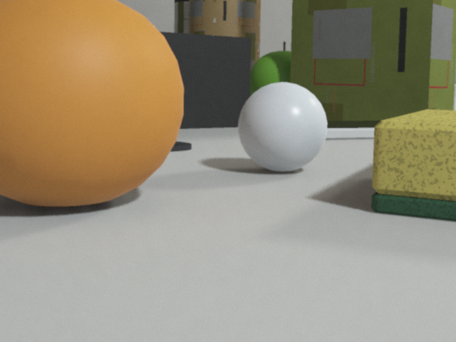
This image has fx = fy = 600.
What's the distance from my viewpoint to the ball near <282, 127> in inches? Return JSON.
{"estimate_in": 9.8}
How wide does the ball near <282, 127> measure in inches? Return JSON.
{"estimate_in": 1.5}
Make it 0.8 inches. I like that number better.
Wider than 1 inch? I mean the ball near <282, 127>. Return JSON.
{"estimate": true}
